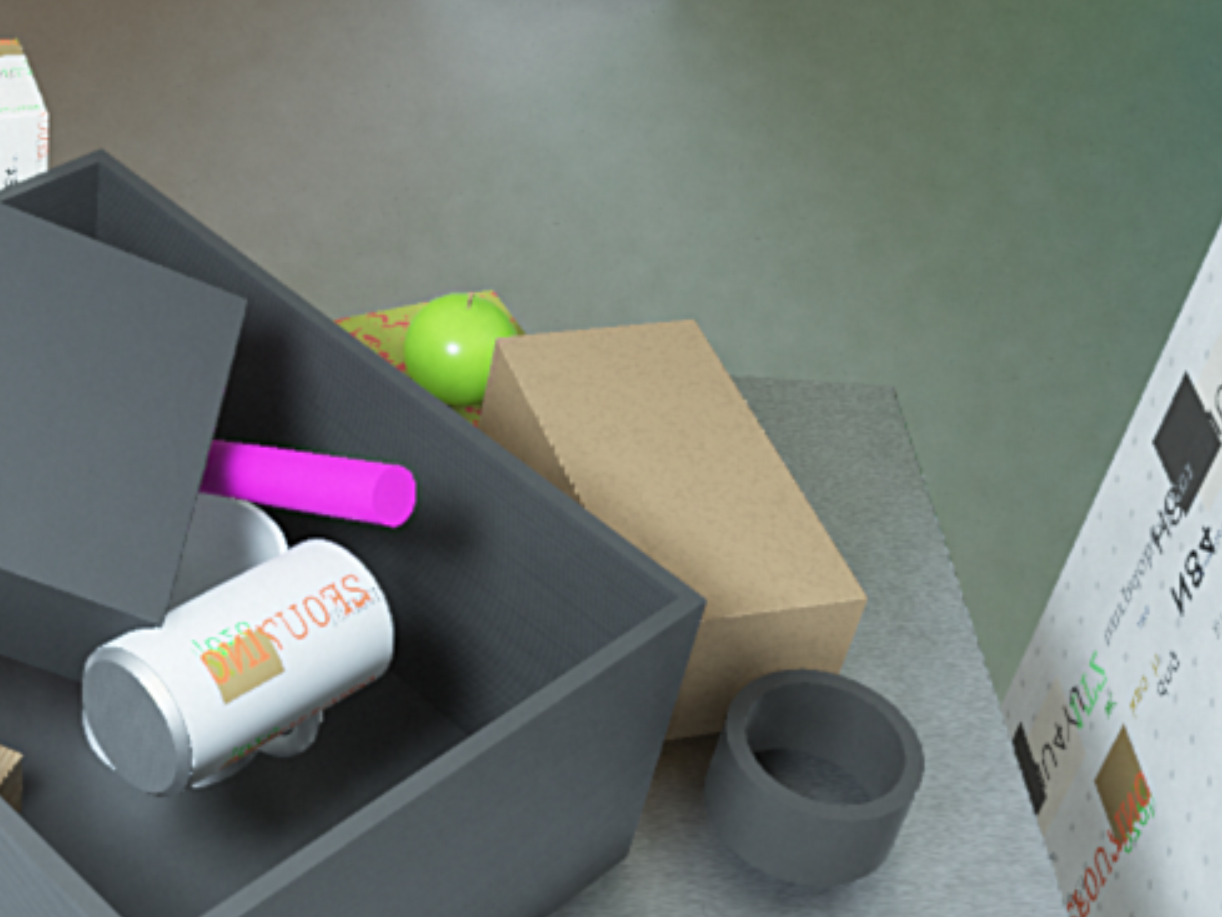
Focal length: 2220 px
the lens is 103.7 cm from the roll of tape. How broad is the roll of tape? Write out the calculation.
Depth = 103.7 cm (from the question)
Edge pixels: (719, 746), (908, 809)
Apparent size = sqrt((908 - 719)^2 + (809 - 746)^2) = 199 px
Real size = depth * apparent size / focal length = 103.7 * 199 / 2220 = 9.3 cm
